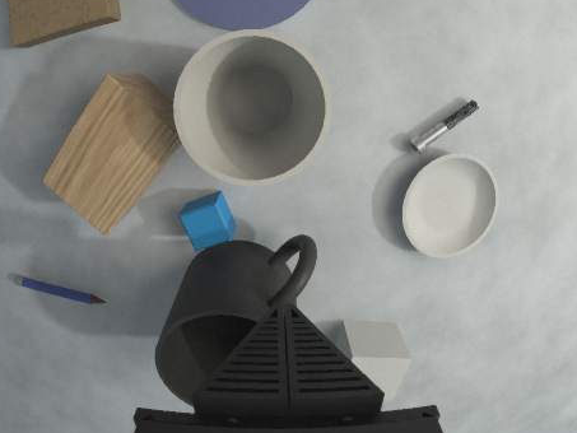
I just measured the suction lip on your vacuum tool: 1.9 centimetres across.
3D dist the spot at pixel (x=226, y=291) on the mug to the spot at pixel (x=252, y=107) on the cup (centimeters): 11.3
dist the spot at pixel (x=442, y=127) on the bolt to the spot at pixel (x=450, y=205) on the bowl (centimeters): 5.9
